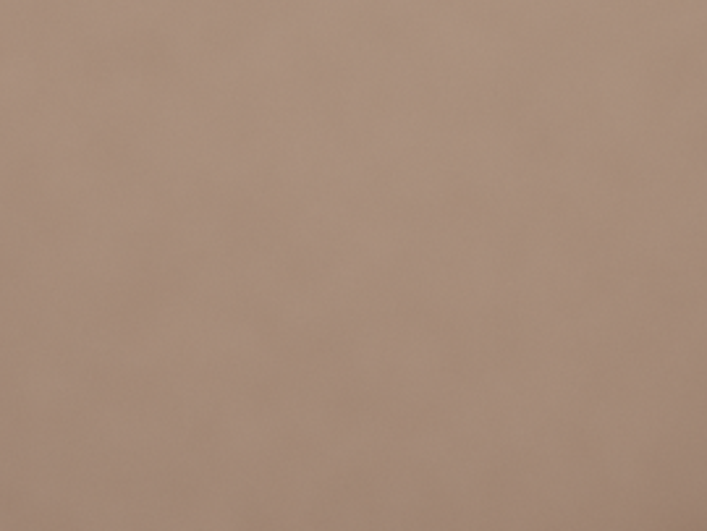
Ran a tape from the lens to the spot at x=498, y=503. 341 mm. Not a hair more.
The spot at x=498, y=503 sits 341 mm from the camera.
